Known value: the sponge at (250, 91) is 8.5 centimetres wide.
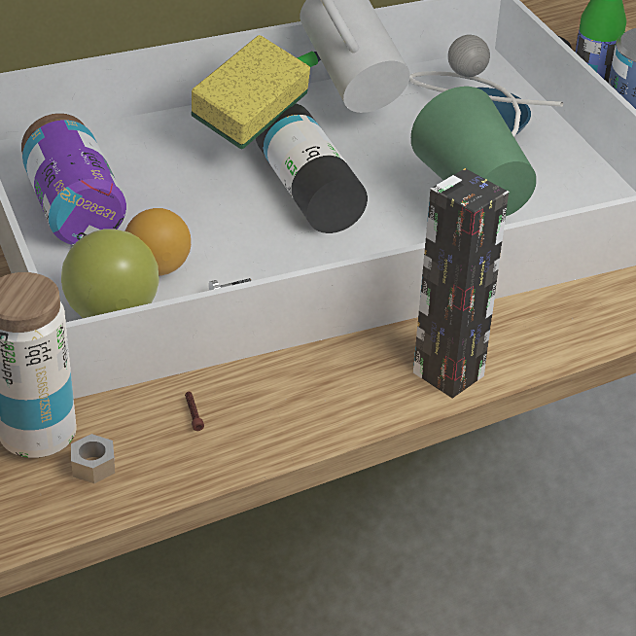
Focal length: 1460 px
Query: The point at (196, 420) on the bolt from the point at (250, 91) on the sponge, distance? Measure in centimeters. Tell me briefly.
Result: Straight line: 43.3 centimetres.
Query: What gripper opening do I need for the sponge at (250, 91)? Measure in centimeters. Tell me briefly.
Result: According to the information above, 8.5 centimetres.
